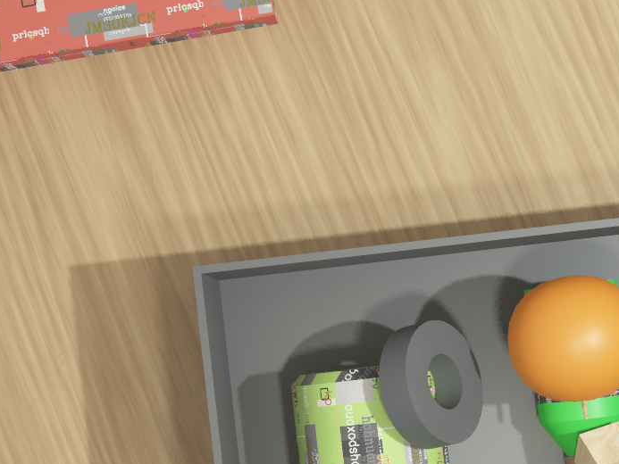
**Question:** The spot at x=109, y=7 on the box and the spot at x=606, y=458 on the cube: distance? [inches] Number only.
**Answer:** 15.6

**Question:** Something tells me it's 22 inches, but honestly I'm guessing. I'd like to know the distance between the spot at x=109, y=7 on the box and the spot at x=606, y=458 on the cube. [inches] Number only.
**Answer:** 15.6

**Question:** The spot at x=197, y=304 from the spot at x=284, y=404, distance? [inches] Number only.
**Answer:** 5.4

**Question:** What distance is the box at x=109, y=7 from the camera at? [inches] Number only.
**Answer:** 50.1

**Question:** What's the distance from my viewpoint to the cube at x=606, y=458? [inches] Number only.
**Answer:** 47.4

